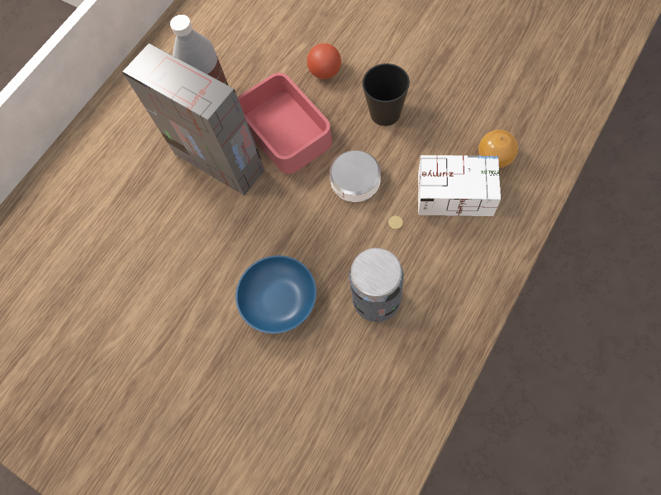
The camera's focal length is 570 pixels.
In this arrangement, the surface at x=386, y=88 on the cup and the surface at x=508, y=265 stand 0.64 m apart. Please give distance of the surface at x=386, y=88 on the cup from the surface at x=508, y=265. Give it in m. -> It's 0.64 m, as stated.
